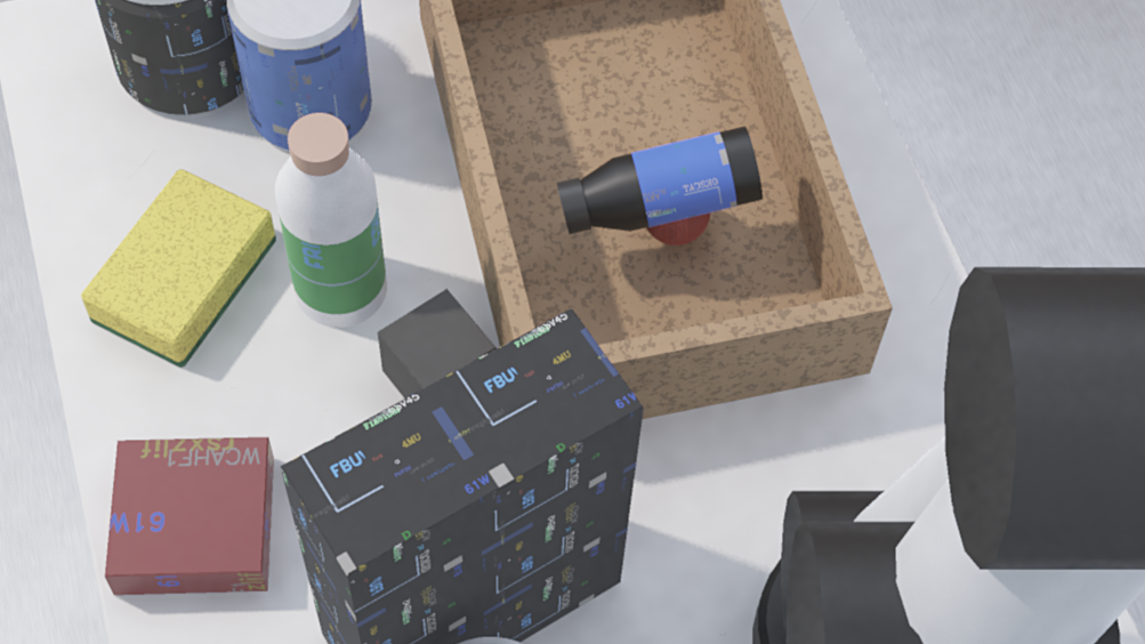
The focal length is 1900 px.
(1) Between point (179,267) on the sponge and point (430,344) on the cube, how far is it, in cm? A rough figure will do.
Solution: 15 centimetres
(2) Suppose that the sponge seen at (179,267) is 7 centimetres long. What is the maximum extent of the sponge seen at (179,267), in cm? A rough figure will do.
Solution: 7 centimetres
